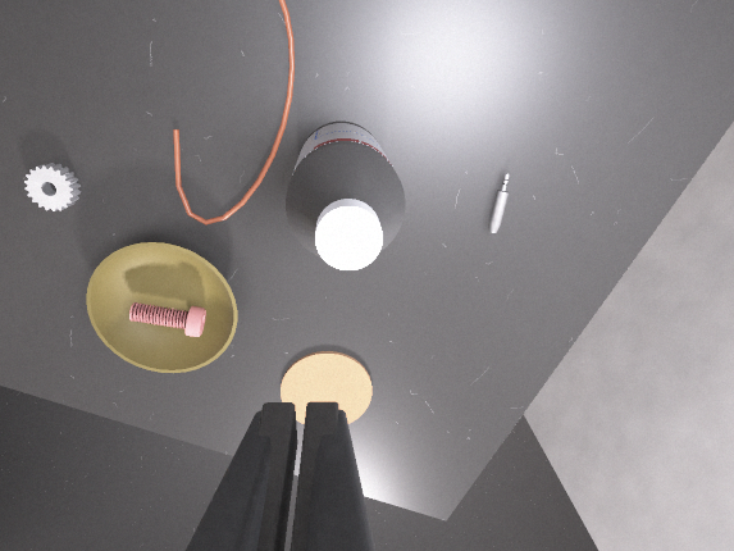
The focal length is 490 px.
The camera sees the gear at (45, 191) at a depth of 0.365 m.
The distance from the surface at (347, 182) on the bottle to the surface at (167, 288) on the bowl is 0.238 m.
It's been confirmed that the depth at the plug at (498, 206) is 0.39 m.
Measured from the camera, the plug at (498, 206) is 0.39 m away.
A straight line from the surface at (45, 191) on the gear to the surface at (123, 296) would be 0.096 m long.
